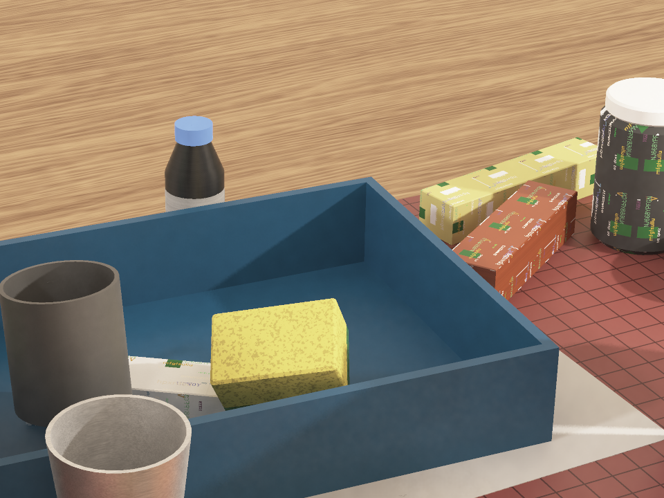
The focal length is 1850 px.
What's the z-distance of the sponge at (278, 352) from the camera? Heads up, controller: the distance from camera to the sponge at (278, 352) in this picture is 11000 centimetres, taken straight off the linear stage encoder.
That 11000 centimetres doesn't fit this picture. I'd estimate 123.6 centimetres.
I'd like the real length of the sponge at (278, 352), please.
Approximately 9.3 centimetres.
